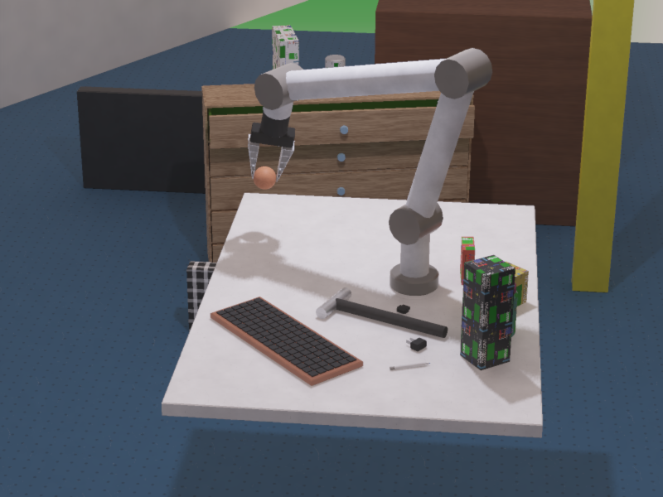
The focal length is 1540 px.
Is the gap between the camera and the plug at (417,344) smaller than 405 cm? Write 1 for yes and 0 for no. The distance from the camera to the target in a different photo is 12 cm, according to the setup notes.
1.
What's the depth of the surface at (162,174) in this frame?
~583 cm.
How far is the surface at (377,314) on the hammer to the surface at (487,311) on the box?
~31 cm.
